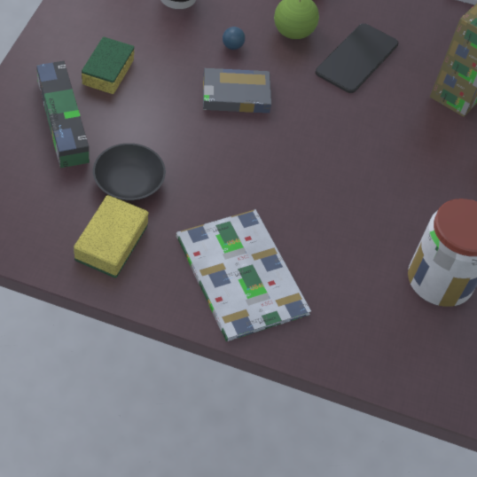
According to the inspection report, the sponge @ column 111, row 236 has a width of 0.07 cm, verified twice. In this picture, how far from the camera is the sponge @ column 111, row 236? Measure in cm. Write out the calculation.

0.07 cm can't be right, so I'll go by the picture.
True size ≈ 7.2 cm
Endpoints: (89, 223), (133, 249)
Apparent size = sqrt((133 - 89)^2 + (249 - 223)^2) = 51 px
Focal length ≈ 950 px
Depth = focal length * true size / apparent size = 950 * 7.2 / 51 = 134.1 cm
